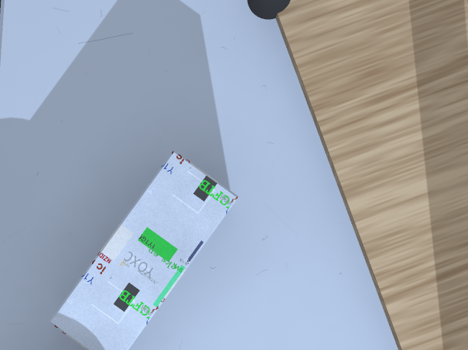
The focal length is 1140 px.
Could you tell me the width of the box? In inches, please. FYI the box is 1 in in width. 1 in.
